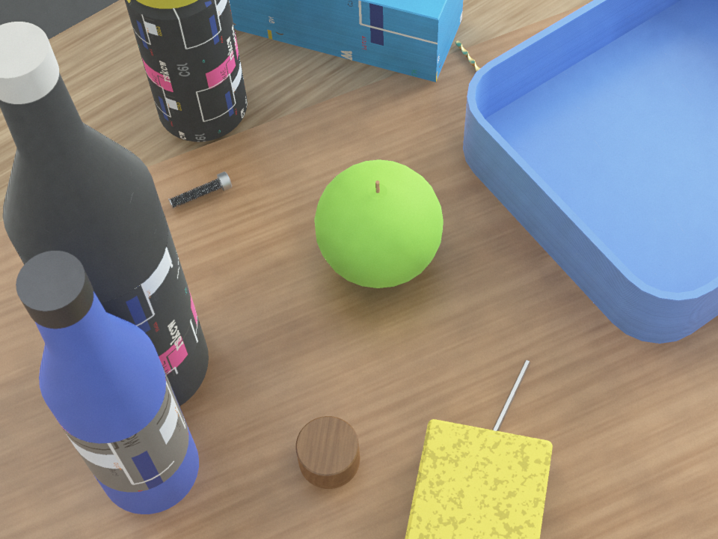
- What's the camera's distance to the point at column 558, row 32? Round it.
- 0.8 m
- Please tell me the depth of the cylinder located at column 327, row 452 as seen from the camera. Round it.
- 0.68 m
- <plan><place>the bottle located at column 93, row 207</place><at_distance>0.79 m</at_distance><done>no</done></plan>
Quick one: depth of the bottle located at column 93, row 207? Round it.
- 0.54 m
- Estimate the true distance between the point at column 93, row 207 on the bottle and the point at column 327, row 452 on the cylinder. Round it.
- 0.22 m
